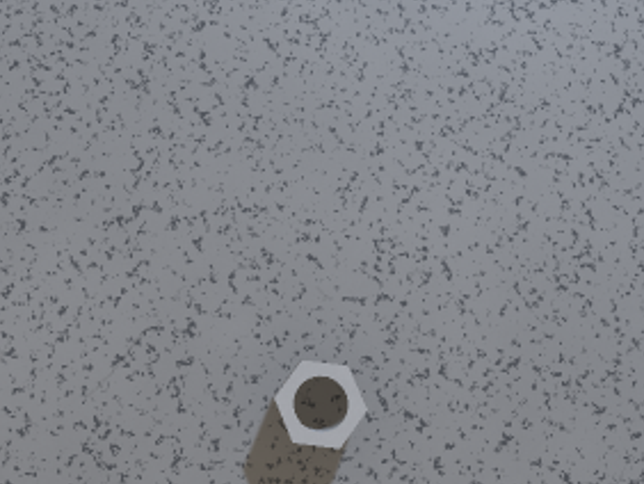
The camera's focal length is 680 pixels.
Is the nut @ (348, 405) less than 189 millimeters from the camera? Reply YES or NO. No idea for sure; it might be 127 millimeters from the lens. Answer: YES
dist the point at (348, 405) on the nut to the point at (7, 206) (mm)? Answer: Roughly 101 millimeters.
